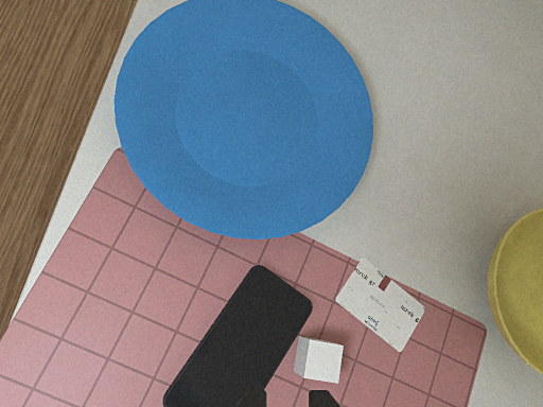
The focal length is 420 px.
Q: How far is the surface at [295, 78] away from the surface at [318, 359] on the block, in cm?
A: Around 28.3 cm.
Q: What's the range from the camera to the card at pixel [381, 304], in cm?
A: Around 42.3 cm.
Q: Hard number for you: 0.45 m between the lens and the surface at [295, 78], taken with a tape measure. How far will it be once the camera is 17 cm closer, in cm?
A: 28 cm.
